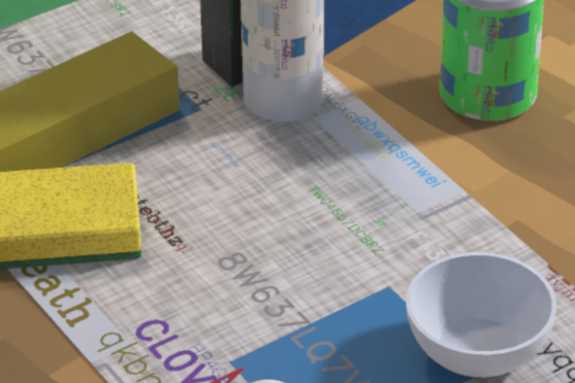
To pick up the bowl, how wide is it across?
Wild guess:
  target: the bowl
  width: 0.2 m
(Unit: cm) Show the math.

Depth ≈ 152.4 cm
Endpoints: (407, 314), (554, 314)
Apparent size = 554 − 407 = 147 px
Focal length ≈ 2310 px
True size = depth × apparent size ÷ focal length = 152.4 × 147 ÷ 2310 = 9.7 cm
